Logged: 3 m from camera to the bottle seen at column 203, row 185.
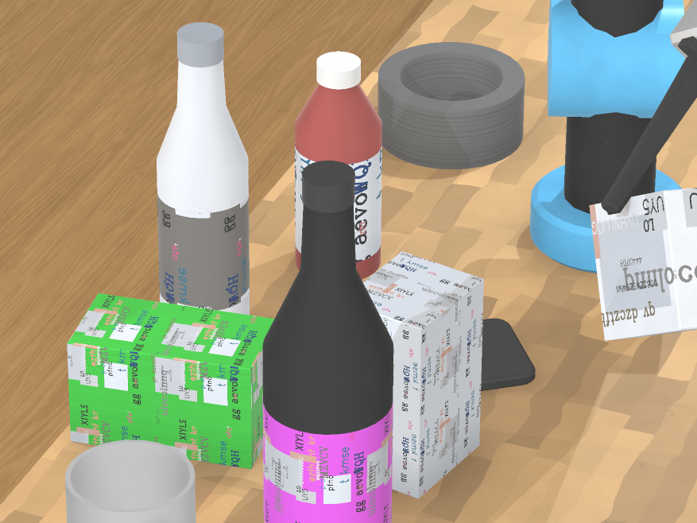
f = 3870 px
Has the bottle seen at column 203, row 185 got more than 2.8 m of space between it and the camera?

yes

